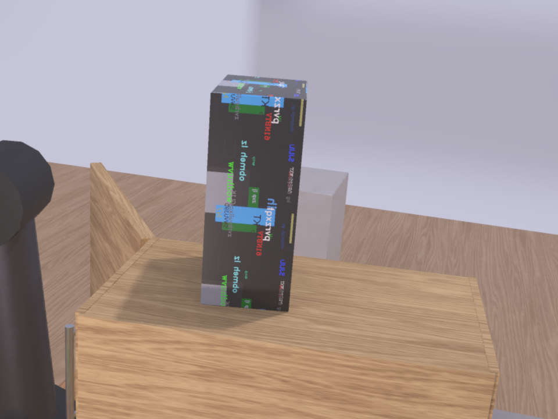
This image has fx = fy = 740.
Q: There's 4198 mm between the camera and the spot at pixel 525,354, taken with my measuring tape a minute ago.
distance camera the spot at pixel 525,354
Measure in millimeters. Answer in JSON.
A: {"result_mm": 4198}
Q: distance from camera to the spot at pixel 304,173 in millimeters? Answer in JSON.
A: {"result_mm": 5017}
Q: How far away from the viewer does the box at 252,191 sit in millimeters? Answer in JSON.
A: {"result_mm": 700}
